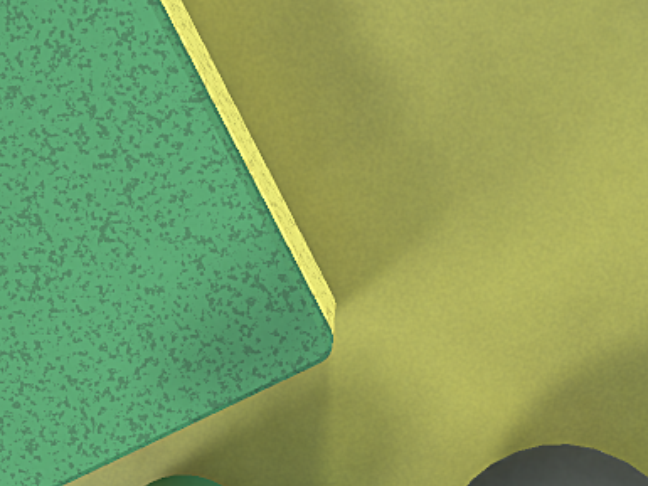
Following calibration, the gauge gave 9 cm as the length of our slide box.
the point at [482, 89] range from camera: 18.3 cm
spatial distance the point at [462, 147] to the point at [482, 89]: 1 cm
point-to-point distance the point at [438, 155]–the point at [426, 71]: 1.4 cm
